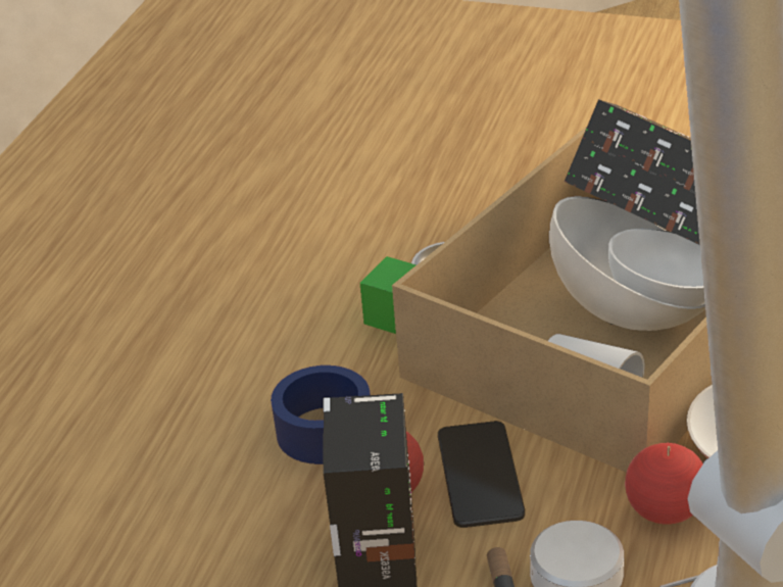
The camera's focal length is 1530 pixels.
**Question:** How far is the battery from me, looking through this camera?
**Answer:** 138cm

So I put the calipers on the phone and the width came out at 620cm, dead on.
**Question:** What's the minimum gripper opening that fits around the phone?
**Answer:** I think there's been a mix-up: it looks like 7cm, not 620cm.

